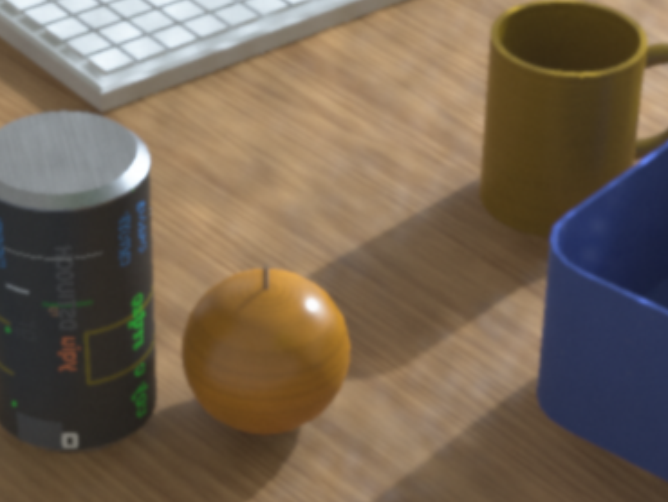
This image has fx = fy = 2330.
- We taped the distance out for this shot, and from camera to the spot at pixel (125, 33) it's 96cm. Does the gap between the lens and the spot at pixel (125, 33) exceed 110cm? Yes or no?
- no
